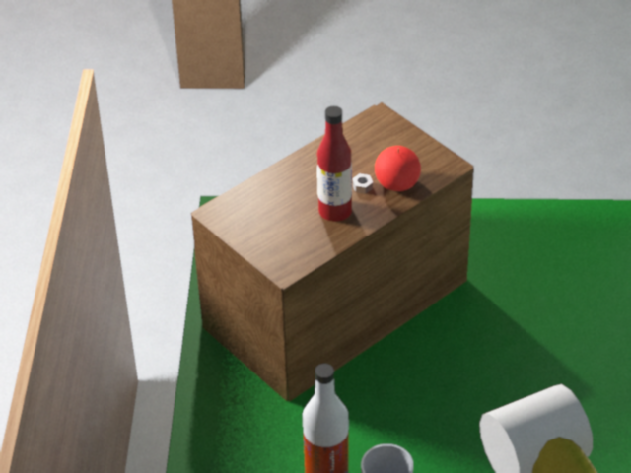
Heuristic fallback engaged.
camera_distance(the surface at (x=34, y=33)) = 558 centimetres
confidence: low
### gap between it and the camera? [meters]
4.84

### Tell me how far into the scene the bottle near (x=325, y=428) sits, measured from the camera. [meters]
2.73

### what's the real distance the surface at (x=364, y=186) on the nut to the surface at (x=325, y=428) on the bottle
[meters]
0.48

